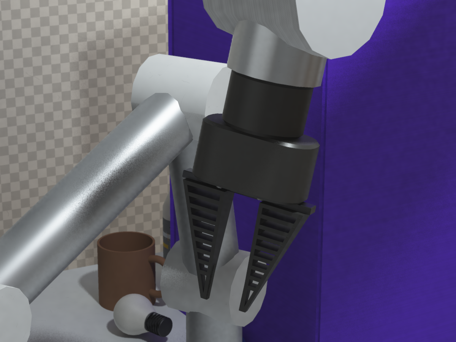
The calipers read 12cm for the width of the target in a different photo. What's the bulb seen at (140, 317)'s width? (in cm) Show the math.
Depth ≈ 158.1 cm
Edges: (142, 333), (144, 296)
Size in pixels = sqrt((144 - 142)^2 + (333 - 296)^2) = 37 px
Focal length ≈ 1250 px
True size = depth * size in pixels / focal length = 158.1 * 37 / 1250 = 4.7 cm
